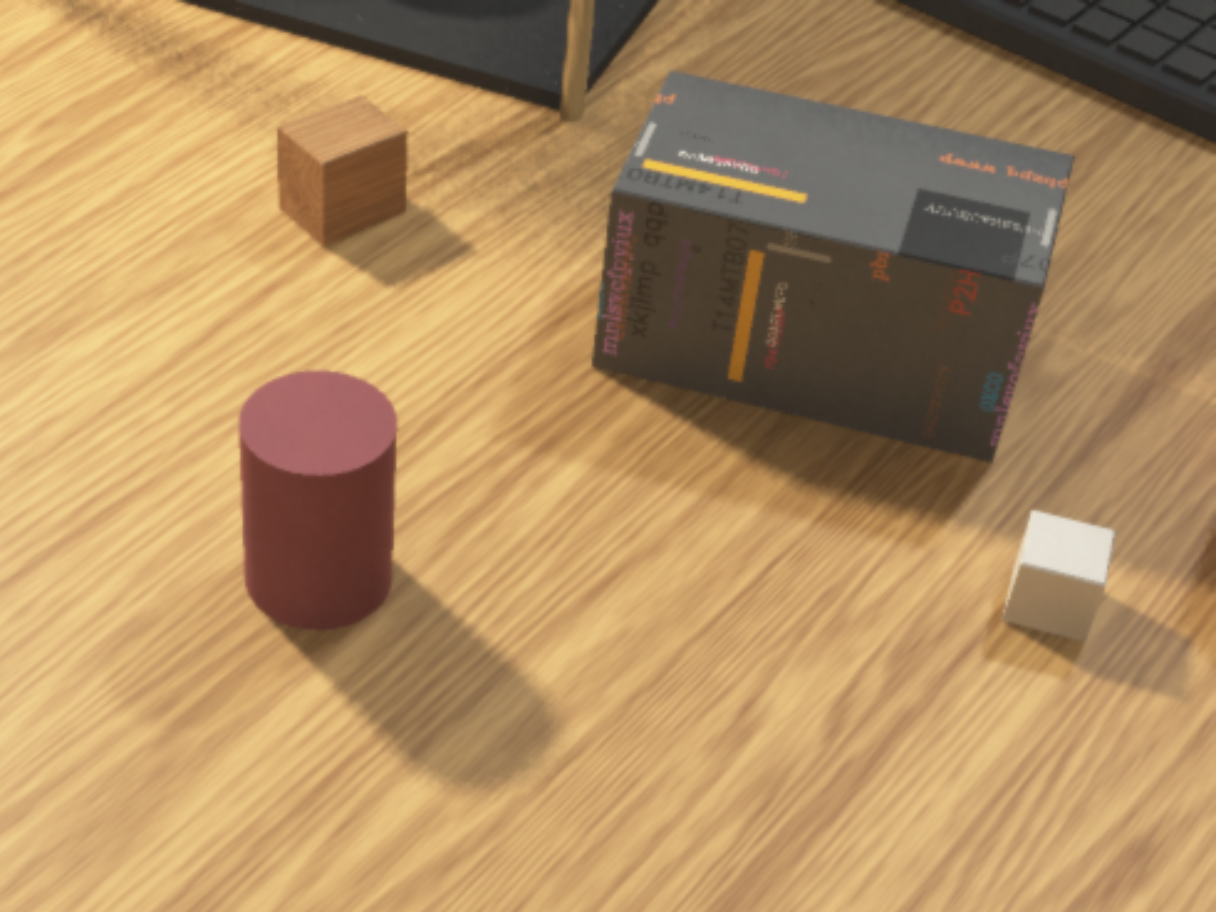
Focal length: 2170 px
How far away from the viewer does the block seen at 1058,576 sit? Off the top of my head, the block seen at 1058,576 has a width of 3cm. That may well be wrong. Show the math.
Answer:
True size ≈ 2.4 cm
Edges: (1017, 565), (1104, 587)
Size in the image = √((1104 − 1017)² + (587 − 565)²) = 90 px
Distance = focal length × true size ÷ size in the image = 2170 × 2.4 ÷ 90 = 57.9 cm
